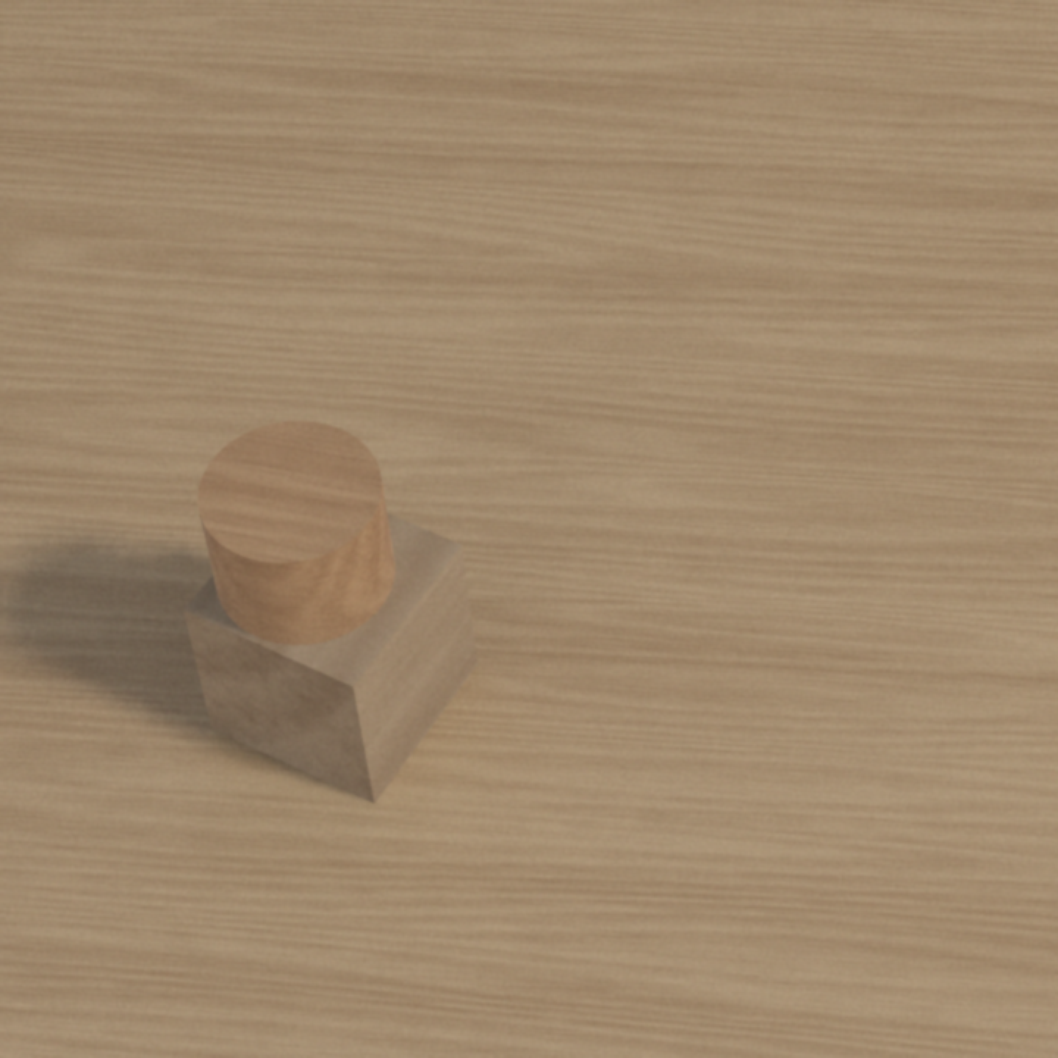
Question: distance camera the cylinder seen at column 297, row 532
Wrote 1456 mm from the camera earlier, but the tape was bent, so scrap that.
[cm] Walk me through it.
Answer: True span ≈ 2.9 cm
Opposite edges: (208, 547), (387, 517)
Span in pixels = sqrt((387 - 208)^2 + (547 - 517)^2) = 181 px
Focal length ≈ 3460 px
Depth = focal length * true span / span in pixels = 3460 * 2.9 / 181 = 55.4 cm
